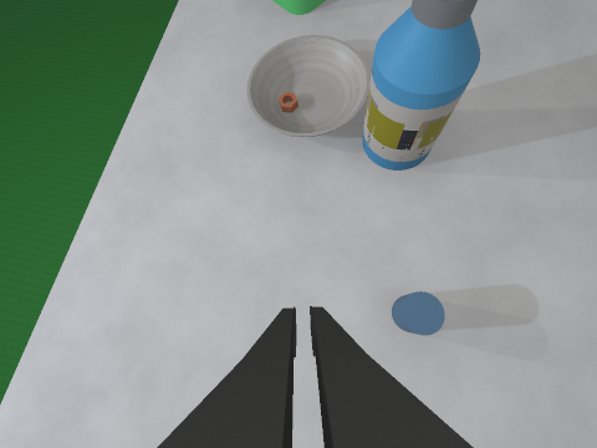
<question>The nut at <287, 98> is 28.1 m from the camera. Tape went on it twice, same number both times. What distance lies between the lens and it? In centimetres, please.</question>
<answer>About 28.1 centimetres, going by the photo. Is 28.1 m a typo?</answer>
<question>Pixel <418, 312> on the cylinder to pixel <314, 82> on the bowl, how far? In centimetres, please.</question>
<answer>22.7 centimetres.</answer>
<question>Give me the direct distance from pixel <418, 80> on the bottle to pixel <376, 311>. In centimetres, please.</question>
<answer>15.8 centimetres.</answer>
